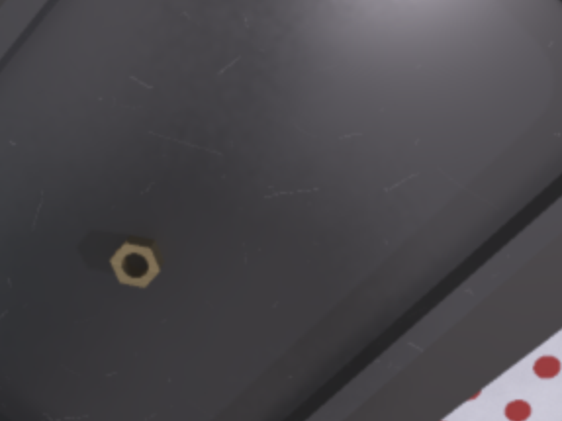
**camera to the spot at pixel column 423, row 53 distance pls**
That's 22.7 cm.

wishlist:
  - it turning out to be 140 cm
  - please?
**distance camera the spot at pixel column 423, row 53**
Looks like 22.7 cm.

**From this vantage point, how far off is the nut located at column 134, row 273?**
25.3 cm from the camera.

